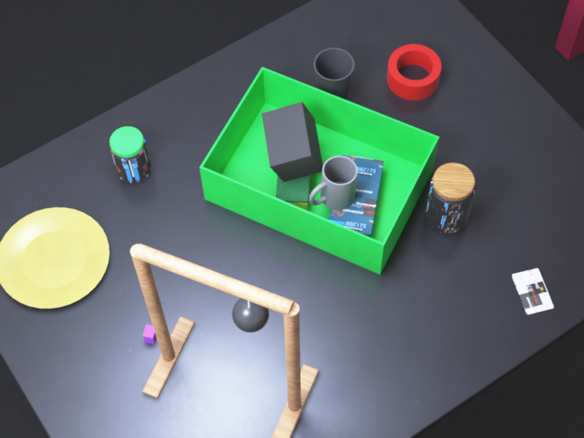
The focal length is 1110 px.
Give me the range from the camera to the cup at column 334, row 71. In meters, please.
approximately 2.29m
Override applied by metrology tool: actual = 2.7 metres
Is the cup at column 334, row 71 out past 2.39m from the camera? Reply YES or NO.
YES
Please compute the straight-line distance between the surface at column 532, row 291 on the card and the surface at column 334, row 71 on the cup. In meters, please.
approximately 0.71m
